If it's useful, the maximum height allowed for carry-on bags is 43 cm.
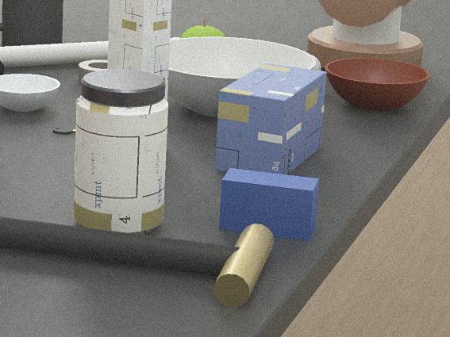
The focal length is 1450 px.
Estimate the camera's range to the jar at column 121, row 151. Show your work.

Real span ≈ 7.4 cm
Edges: (76, 149), (165, 153)
Span in the image = sqrt((165 - 76)^2 + (153 - 149)^2) = 89 px
Depth = focal length * real span / span in the image = 1450 * 7.4 / 89 = 120.6 cm
